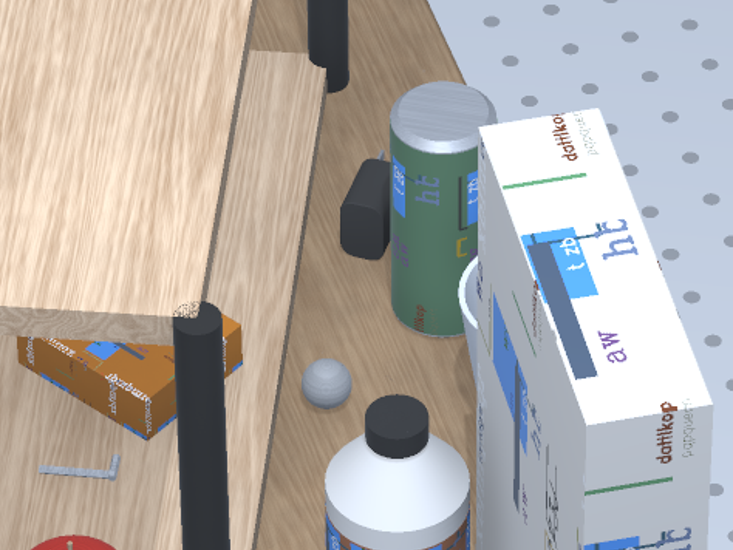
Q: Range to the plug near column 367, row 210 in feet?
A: 10 ft.
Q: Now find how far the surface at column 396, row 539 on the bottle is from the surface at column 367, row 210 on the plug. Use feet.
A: 1 ft.
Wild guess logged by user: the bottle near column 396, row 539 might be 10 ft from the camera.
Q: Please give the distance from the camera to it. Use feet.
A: 9.2 ft.
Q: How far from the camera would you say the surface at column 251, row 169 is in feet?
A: 10.2 ft.
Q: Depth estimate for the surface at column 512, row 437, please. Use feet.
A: 9.1 ft.
